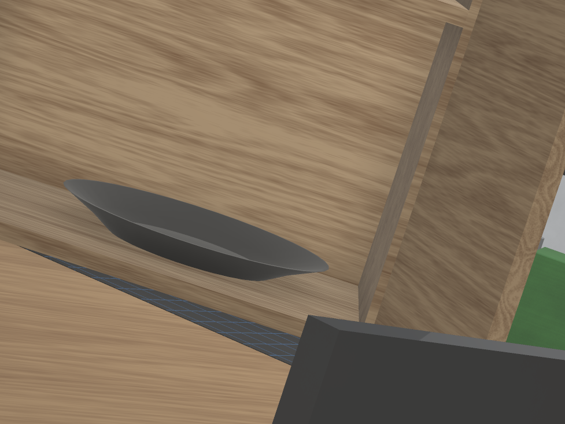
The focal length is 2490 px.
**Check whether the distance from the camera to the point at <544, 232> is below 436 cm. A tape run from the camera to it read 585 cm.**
no

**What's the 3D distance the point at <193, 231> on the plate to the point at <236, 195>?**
6 cm

